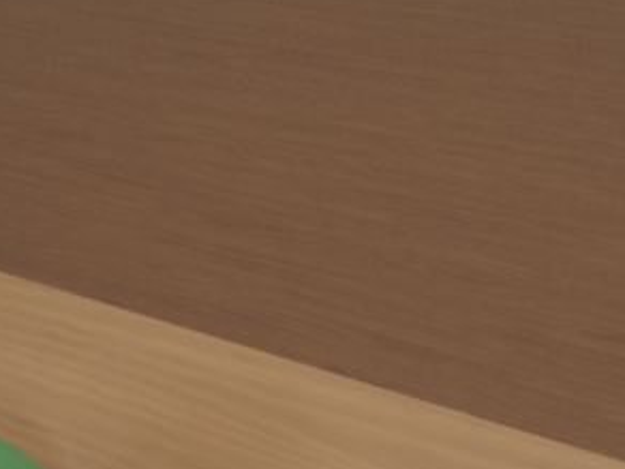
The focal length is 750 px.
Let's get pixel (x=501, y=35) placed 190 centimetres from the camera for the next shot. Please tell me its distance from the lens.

250 centimetres or so.

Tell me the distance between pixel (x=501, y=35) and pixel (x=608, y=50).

About 34 centimetres, straight-line.

